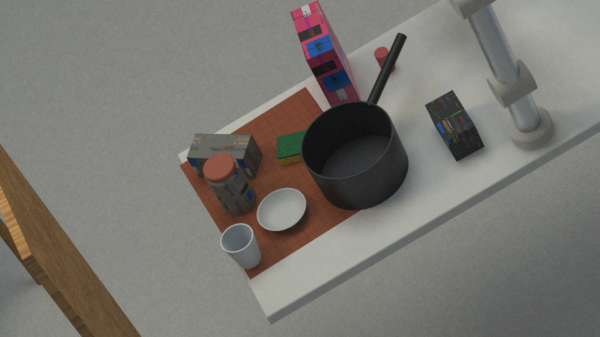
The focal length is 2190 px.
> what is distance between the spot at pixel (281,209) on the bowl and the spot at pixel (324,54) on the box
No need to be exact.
0.3 metres
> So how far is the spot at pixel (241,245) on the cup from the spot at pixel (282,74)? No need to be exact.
1.5 metres
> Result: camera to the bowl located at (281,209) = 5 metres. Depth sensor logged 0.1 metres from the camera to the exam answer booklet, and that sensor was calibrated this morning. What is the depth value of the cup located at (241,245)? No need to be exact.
5 metres
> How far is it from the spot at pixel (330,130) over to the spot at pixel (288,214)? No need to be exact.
0.2 metres
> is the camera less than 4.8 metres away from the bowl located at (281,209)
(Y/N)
N
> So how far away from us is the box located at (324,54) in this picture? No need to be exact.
5 metres
